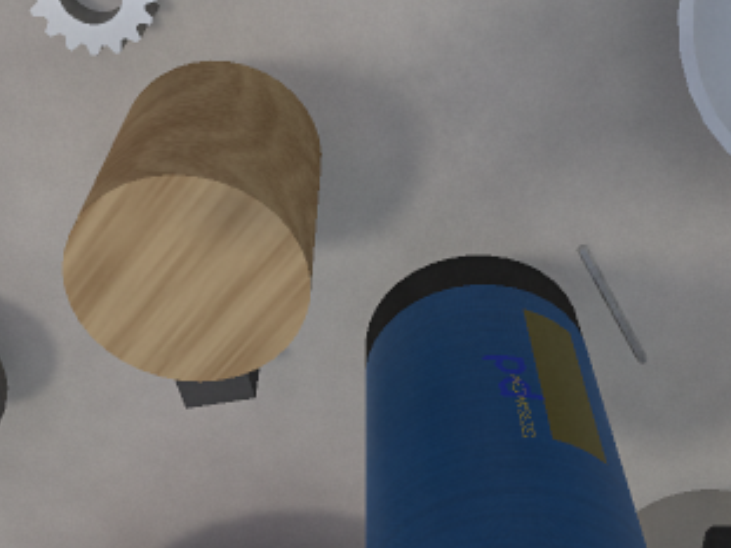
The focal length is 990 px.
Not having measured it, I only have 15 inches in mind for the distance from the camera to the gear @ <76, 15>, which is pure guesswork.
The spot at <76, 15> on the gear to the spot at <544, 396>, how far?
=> 5.6 inches
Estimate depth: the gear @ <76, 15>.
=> 9.2 inches
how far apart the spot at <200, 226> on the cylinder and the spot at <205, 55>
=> 2.5 inches
